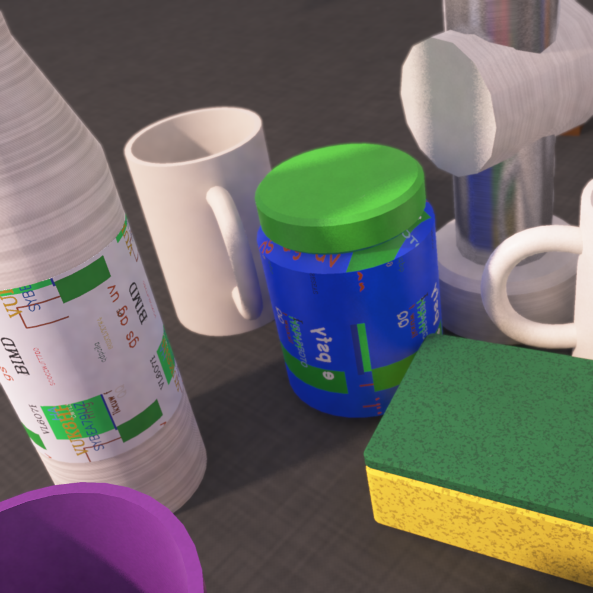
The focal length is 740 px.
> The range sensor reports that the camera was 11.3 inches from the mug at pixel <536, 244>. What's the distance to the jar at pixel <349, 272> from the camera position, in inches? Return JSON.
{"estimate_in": 10.8}
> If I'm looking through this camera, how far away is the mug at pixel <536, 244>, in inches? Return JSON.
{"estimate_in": 11.3}
